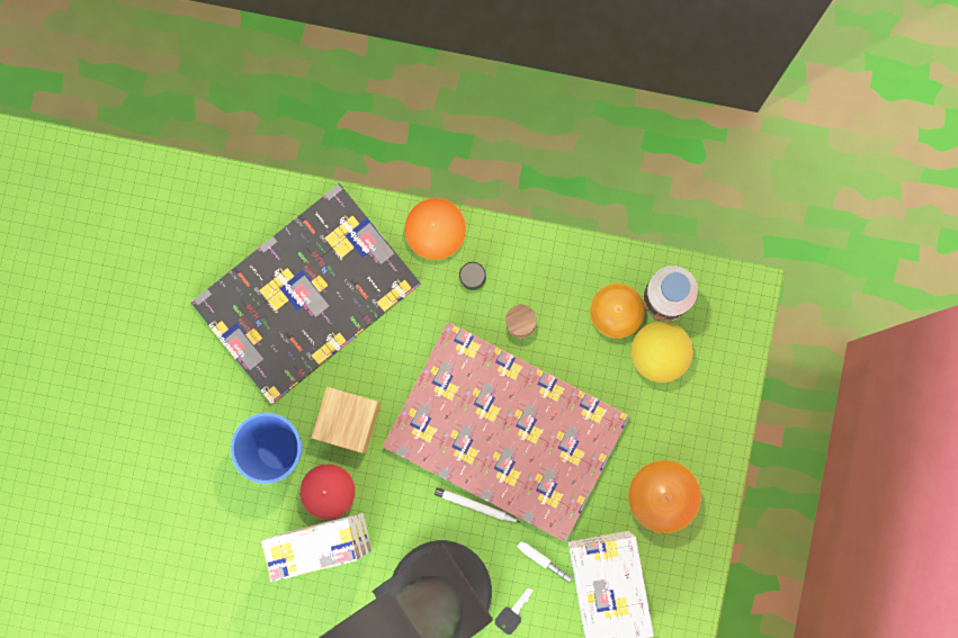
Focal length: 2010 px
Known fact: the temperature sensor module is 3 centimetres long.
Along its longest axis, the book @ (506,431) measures 22 centimetres.
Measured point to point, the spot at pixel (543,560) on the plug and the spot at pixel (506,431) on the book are 15 centimetres apart.
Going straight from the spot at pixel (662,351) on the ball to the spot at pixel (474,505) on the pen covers 27 centimetres.
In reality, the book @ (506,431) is 15 centimetres wide.
